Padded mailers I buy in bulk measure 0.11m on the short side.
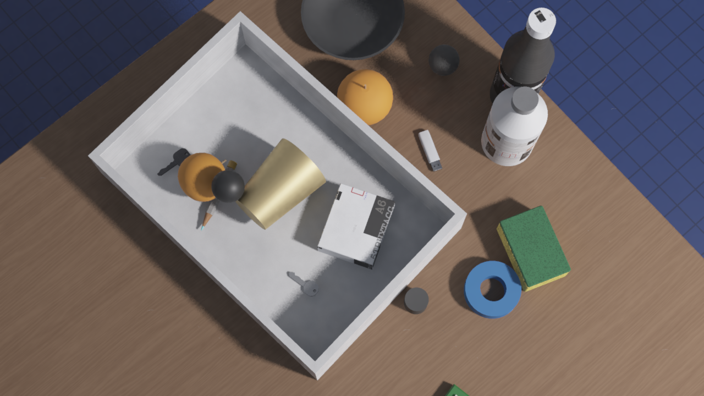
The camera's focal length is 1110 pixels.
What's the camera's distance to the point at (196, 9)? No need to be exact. 2.3m.
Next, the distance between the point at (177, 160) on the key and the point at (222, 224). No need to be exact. 0.1m.
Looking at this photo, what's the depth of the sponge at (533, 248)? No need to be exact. 1.3m.
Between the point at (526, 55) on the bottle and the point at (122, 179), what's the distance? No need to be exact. 0.5m.
